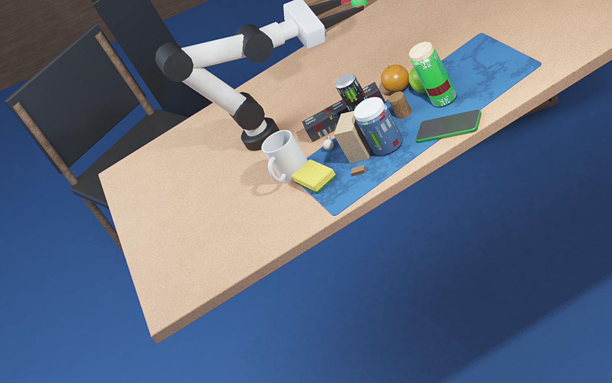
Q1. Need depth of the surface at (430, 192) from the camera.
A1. 3.92 meters.

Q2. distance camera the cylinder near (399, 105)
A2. 2.73 meters.

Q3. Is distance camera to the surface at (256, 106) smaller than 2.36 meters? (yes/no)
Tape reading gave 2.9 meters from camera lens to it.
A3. No.

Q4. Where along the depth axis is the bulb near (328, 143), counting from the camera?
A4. 2.79 meters.

